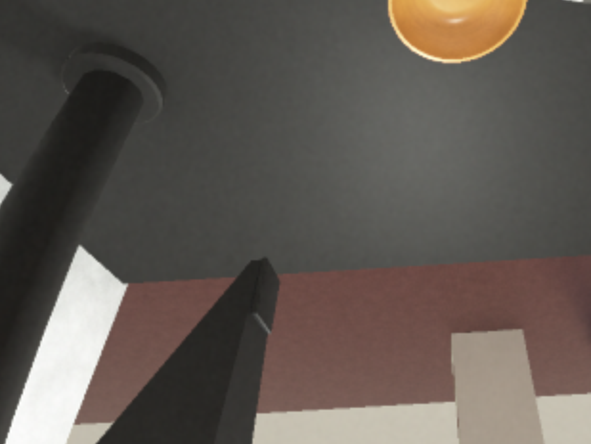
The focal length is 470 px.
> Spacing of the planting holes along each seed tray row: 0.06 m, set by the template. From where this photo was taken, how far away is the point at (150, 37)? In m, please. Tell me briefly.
Looks like 0.48 m.
